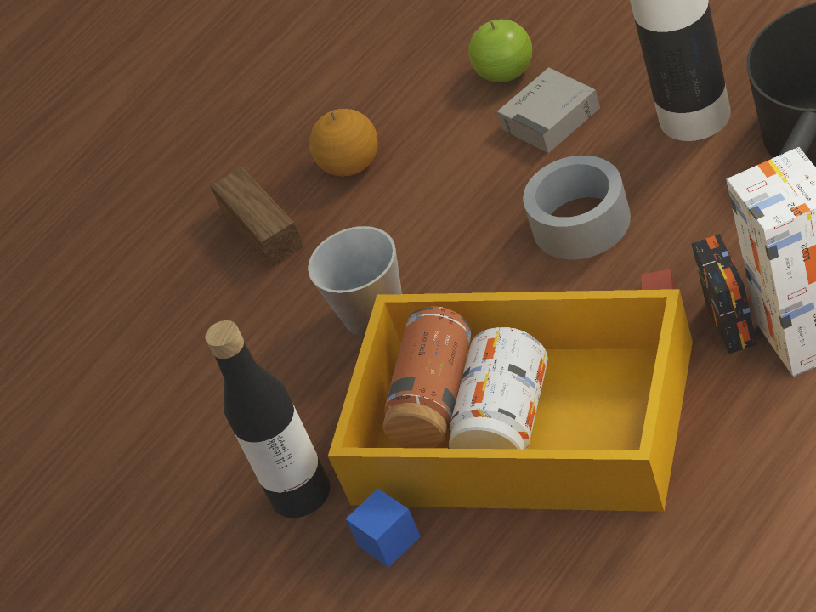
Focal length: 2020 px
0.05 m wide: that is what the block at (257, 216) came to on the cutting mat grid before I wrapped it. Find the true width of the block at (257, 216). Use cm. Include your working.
Actual size = 5.0 cm, as given
No estimate is needed, so the answer is 5.0 cm.
